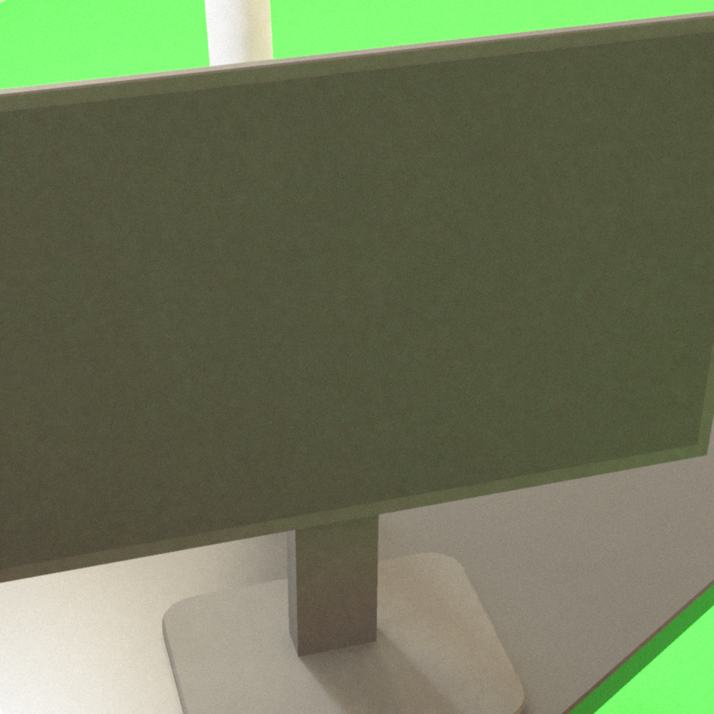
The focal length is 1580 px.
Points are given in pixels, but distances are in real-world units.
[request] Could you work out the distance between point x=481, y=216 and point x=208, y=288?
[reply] 160 mm
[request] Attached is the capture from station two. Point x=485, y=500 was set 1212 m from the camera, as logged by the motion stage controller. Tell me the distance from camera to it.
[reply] 1212 m can't be right. It looks like about 1212 mm.
